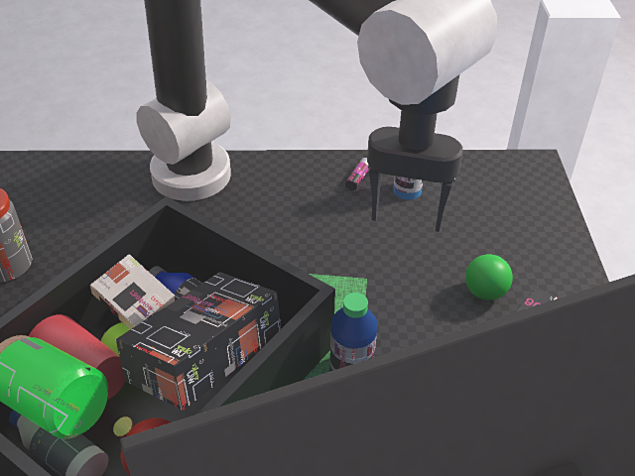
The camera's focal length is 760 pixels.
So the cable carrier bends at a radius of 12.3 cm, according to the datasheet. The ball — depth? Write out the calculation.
Real size ≈ 6.4 cm
Edges: (465, 277), (511, 277)
Size in the image = 511 − 465 = 46 px
Depth = focal length × real size ÷ size in the image = 760 × 6.4 ÷ 46 = 105.7 cm
